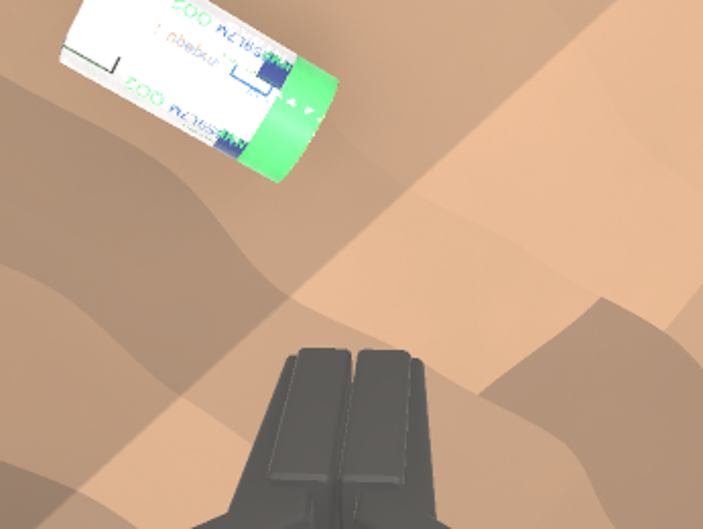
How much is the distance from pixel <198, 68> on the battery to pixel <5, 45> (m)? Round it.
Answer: around 0.05m
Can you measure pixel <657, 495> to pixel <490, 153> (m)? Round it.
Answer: around 0.12m
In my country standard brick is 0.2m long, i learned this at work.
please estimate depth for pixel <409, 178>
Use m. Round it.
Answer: around 0.21m
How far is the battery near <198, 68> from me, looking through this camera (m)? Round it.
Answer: around 0.17m
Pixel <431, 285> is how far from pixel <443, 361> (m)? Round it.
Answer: around 0.02m
